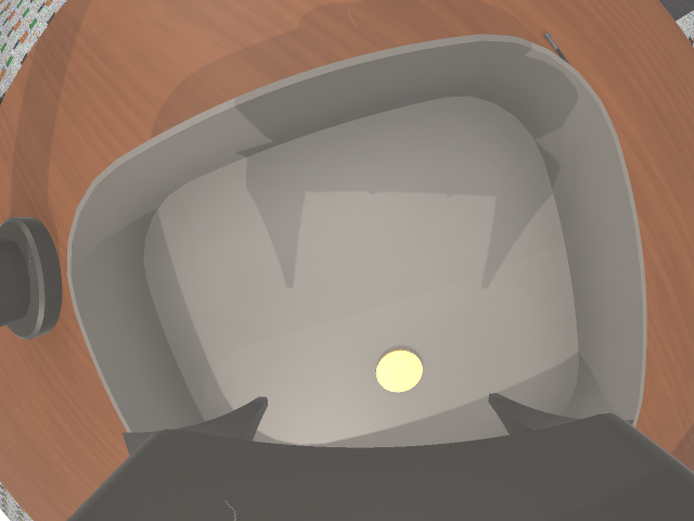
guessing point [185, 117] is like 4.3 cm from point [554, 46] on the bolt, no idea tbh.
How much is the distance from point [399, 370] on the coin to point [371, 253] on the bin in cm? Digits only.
6
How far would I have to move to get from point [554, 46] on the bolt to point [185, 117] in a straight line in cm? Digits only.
21.5
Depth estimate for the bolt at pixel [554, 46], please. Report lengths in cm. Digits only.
13.3
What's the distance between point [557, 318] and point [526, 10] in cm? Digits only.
18.5
